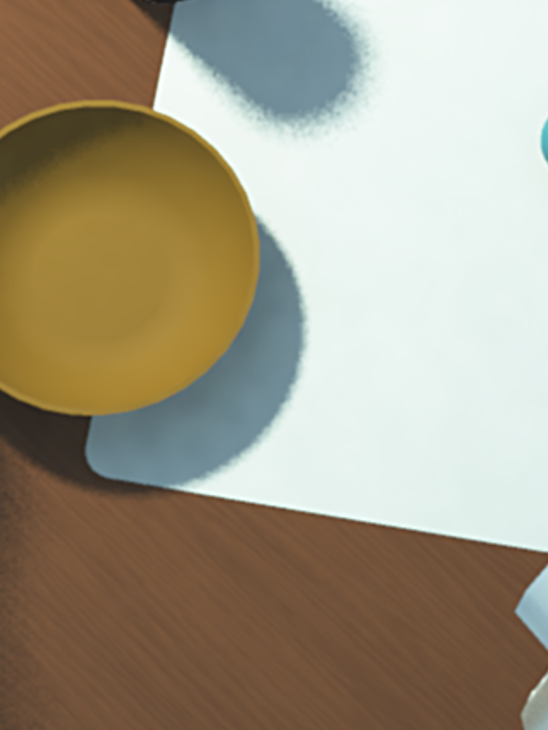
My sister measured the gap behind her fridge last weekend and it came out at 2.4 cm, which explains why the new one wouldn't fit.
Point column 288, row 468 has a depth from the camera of 223 cm.
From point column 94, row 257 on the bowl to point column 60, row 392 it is 8 cm.
